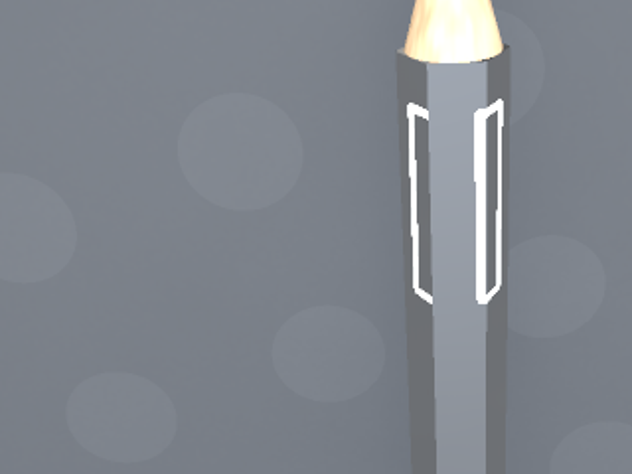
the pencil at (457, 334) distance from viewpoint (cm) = 10.8
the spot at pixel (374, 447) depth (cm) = 12.7
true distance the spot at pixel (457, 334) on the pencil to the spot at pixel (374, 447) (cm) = 2.5
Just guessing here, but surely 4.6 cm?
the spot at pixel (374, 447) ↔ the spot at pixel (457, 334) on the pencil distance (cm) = 2.5
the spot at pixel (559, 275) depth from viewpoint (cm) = 11.6
